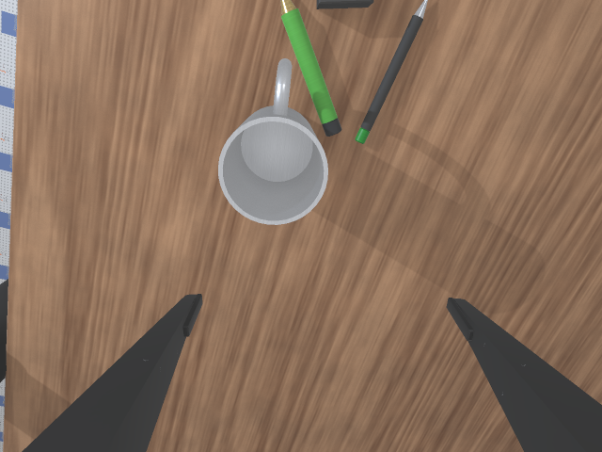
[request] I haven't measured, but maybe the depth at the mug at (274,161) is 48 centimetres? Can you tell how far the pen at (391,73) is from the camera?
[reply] 32.9 centimetres.
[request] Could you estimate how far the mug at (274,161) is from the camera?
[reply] 35.8 centimetres.
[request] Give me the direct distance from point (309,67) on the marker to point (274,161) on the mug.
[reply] 8.9 centimetres.
